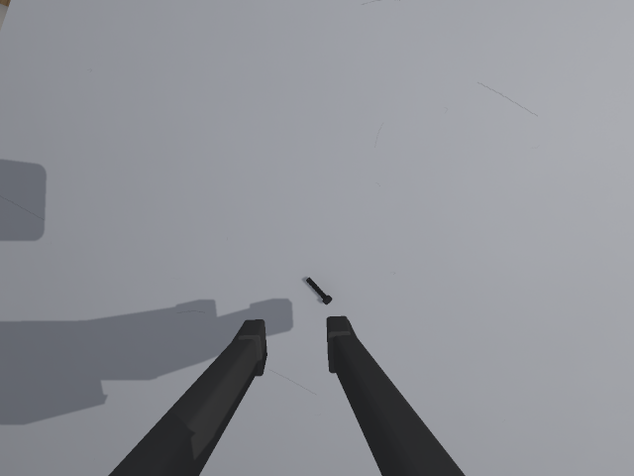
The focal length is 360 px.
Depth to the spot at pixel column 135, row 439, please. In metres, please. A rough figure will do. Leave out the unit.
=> 0.23
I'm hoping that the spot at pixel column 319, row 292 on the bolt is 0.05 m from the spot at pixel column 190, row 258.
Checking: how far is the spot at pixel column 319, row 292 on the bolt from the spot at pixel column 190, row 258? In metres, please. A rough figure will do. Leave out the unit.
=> 0.07
